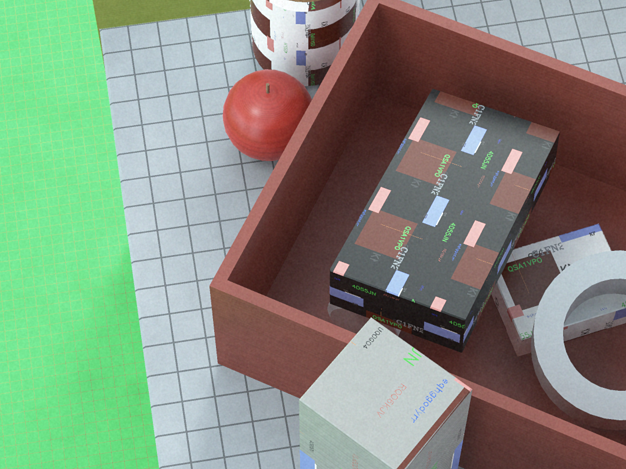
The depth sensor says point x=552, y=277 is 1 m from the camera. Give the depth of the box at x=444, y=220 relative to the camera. Roughly 1 m.
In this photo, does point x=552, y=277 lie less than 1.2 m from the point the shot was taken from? Yes.
